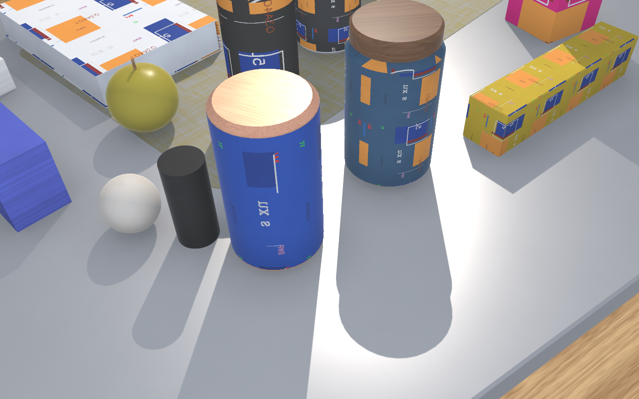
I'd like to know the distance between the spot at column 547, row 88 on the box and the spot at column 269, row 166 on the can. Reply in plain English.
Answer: Somewhere around 26.6 centimeters.
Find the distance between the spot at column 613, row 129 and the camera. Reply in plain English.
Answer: Roughly 51 centimeters from the viewpoint.
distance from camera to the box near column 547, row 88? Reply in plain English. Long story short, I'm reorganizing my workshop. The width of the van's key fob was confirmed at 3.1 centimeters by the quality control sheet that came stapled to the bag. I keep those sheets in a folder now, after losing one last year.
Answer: Its depth is about 48.5 centimeters.
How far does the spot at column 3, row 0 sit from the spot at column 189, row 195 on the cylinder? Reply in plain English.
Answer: Straight line: 286 centimeters.
